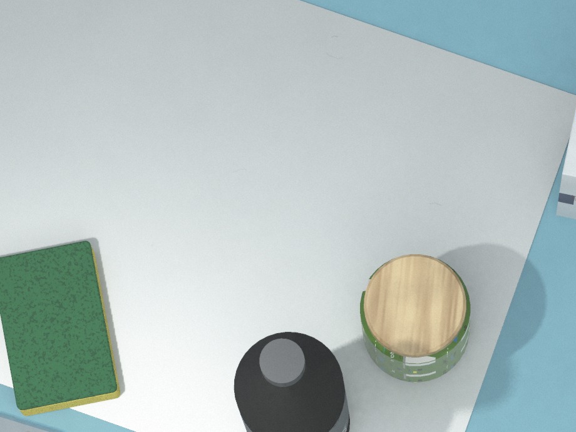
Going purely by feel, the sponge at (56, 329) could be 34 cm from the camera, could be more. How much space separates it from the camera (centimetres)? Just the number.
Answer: 286
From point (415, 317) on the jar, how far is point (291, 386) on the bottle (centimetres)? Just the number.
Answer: 19
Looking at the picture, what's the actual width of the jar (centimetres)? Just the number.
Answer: 8
